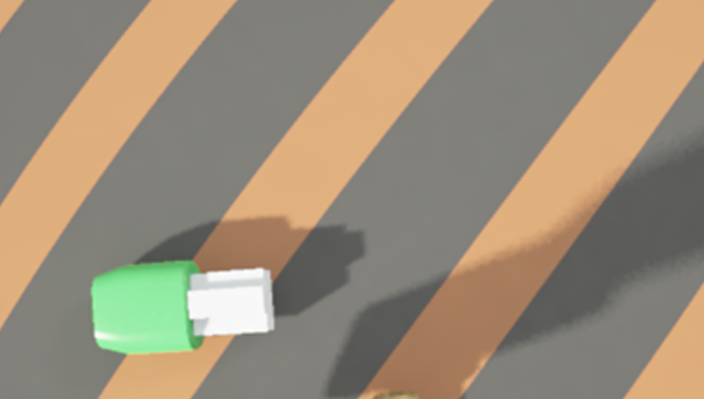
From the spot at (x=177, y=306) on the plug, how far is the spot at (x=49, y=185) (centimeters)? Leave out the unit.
4.4
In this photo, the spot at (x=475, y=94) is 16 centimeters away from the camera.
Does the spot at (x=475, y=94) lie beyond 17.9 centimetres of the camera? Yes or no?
no
